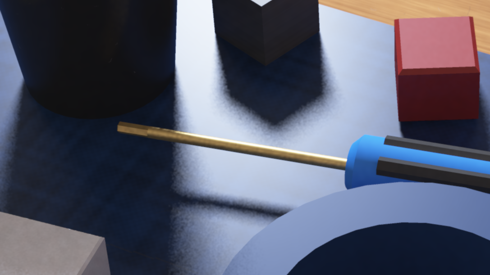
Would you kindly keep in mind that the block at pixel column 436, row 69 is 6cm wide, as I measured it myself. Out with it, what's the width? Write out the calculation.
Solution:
True span = 6.0 cm (from the question)
There's nothing to calculate: the width is 6.0 cm.
